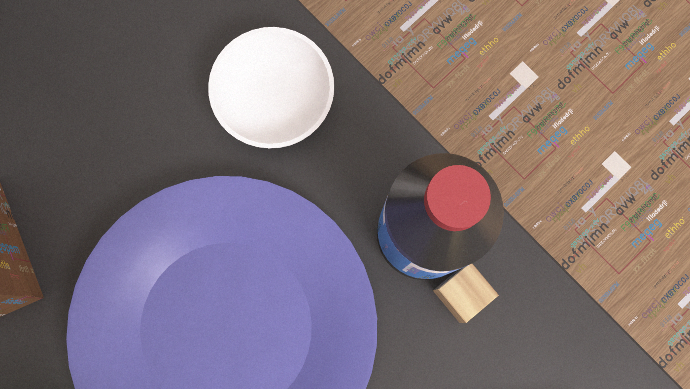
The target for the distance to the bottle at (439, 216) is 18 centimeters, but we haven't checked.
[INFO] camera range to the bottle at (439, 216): 35 centimeters.
